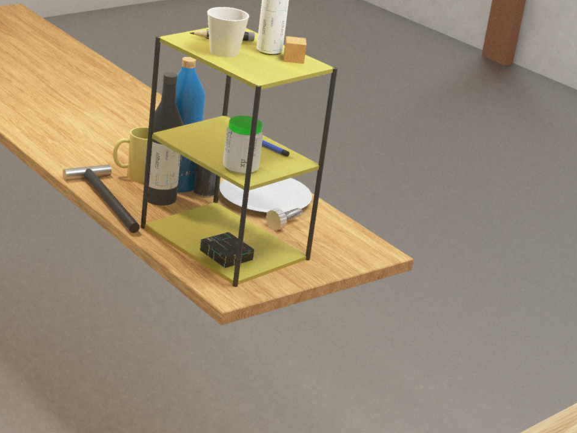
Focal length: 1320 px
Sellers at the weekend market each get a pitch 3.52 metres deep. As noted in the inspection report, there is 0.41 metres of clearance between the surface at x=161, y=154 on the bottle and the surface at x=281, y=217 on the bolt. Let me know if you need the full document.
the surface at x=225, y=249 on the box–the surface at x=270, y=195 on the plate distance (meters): 0.5
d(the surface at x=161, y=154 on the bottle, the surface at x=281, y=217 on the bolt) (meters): 0.41
